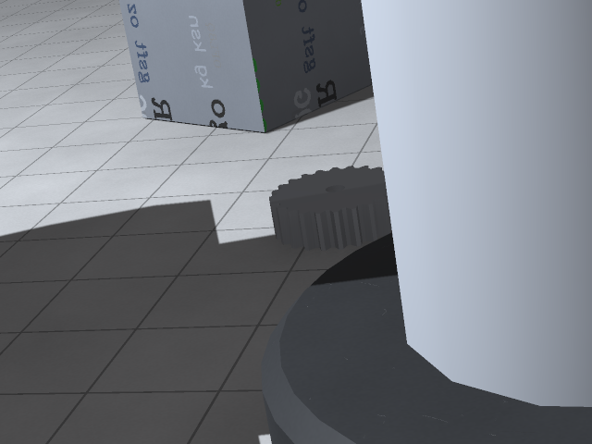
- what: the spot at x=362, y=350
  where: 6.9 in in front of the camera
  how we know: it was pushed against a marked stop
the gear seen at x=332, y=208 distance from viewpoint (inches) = 11.2
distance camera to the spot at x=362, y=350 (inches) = 6.9
